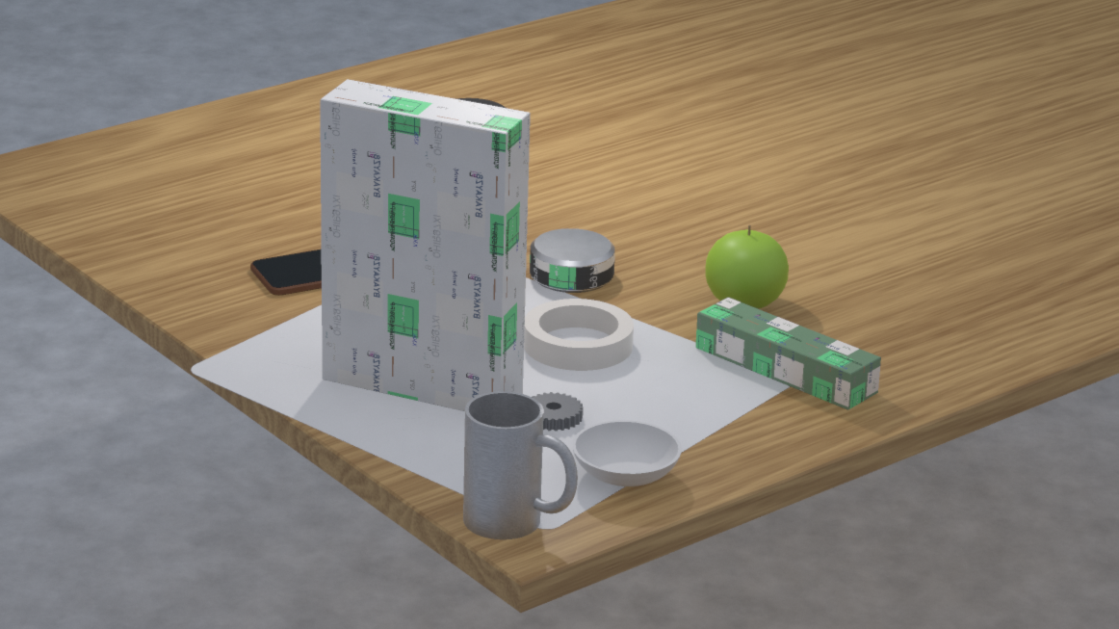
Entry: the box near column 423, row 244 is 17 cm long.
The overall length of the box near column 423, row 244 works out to 17 cm.
